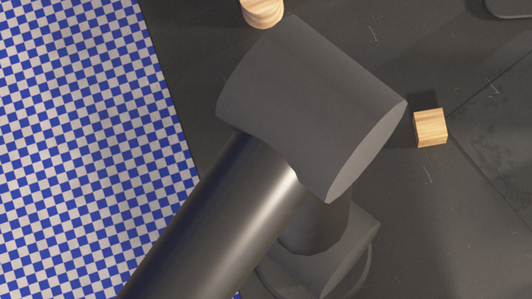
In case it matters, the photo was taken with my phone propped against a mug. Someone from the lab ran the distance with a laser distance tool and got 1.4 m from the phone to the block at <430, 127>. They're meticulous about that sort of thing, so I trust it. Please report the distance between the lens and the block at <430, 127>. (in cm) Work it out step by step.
Depth = 140.0 cm (your figure)
So the depth is 140.0 cm.
